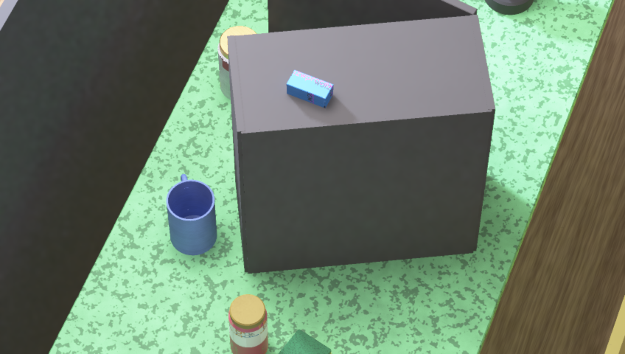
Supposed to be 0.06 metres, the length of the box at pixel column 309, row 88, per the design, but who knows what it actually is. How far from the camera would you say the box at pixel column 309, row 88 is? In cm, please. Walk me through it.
Physical size ≈ 7.0 cm
Edge pixels: (288, 81), (331, 97)
Size in pixels = √((331 - 288)² + (97 - 81)²) = 46 px
Focal length ≈ 2030 px
Depth = focal length × physical size / size in pixels = 2030 × 7.0 / 46 = 308.9 cm
